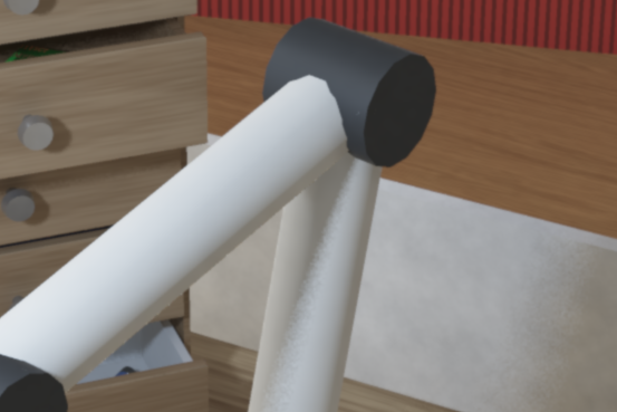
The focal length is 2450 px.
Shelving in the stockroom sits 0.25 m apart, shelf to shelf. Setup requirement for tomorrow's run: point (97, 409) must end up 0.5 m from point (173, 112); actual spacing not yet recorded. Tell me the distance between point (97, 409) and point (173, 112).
0.3 m
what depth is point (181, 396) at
2.1 m
